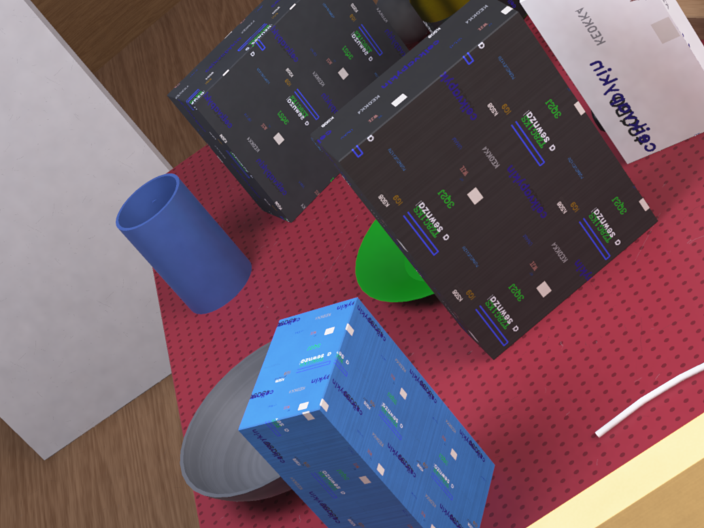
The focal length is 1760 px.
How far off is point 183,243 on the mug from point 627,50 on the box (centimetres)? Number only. 44.1
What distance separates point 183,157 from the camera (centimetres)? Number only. 391.2
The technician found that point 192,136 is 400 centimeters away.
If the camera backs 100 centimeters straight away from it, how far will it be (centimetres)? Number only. 500
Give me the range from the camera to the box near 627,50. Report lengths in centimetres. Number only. 129.8
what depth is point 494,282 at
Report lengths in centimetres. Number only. 126.2
